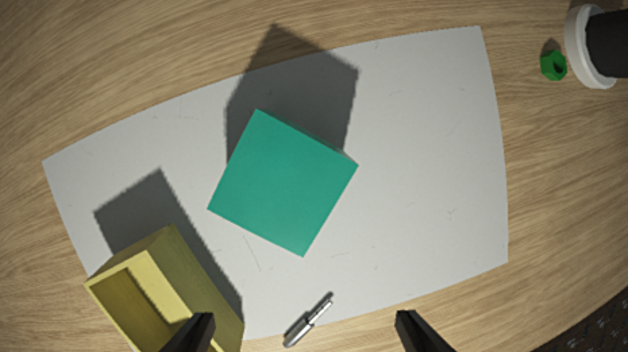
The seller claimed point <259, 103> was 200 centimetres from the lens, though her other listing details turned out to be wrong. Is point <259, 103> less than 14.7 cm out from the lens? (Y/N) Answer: N
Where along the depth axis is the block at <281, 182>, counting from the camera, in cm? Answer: I'd say 17 cm.
